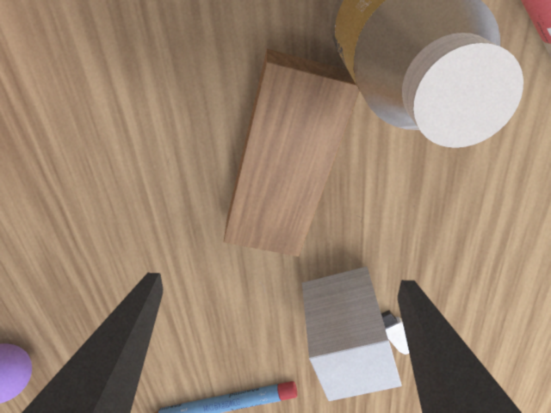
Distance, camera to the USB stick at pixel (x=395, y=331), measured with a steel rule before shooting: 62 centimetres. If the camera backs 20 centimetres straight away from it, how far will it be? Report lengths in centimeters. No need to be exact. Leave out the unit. 82
